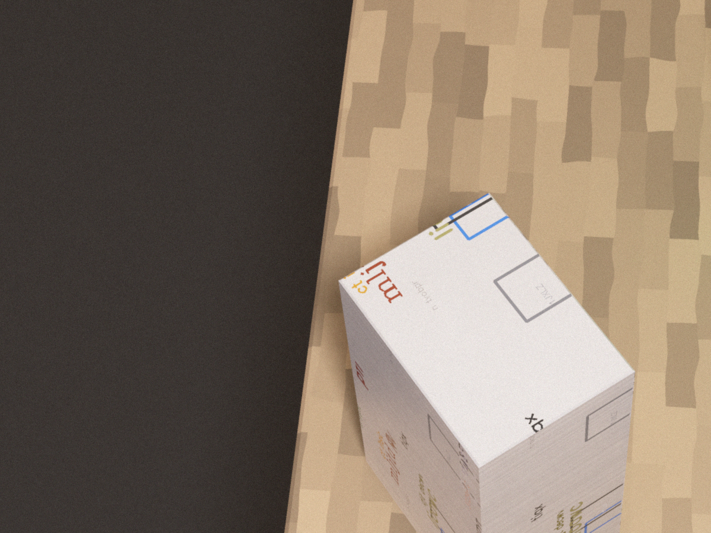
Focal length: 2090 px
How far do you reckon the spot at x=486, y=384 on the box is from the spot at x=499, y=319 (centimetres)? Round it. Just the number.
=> 3
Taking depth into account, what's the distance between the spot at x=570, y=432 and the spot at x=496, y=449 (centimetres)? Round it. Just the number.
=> 4
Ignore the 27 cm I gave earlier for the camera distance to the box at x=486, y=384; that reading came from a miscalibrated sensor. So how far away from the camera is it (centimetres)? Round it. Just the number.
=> 76
